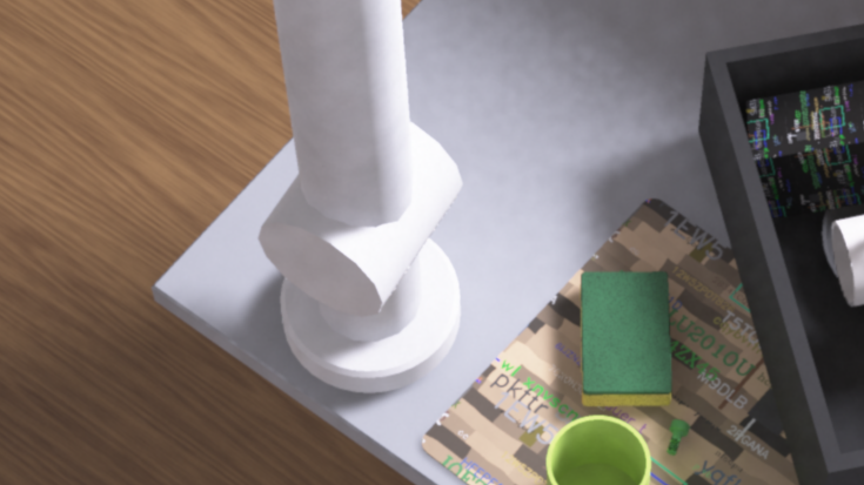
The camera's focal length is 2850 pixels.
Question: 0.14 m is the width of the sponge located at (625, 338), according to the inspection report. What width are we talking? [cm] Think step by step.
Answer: True size = 14.0 cm (from the question)
Answer: 14.0 cm
